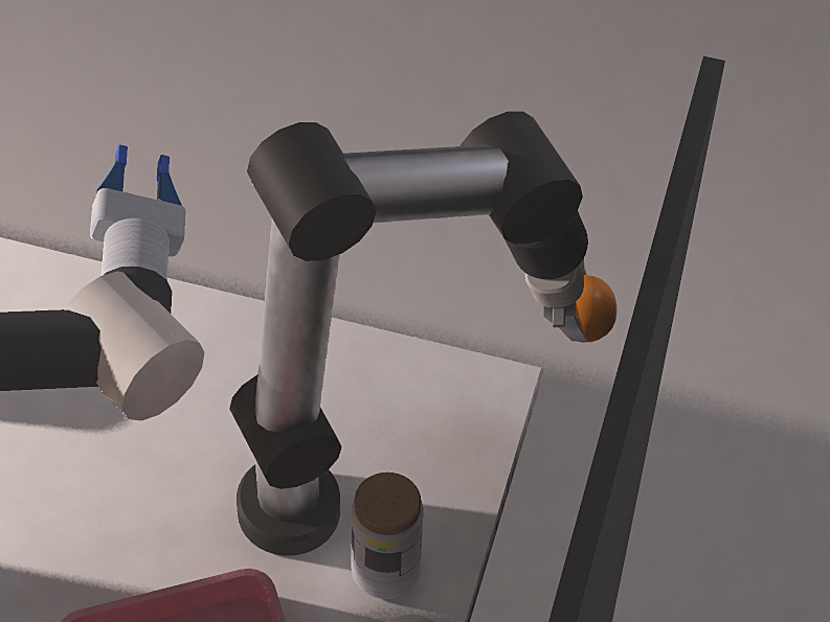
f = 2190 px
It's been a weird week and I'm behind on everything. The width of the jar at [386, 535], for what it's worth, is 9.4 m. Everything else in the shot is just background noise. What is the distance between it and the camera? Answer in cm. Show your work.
9.4 m can't be right, so I'll go by the picture.
Real span ≈ 6.8 cm
Opposite edges: (352, 535), (421, 535)
Span in the image = 421 - 352 = 69 px
Distance = focal length * real span / span in the image = 2190 * 6.8 / 69 = 215.8 cm
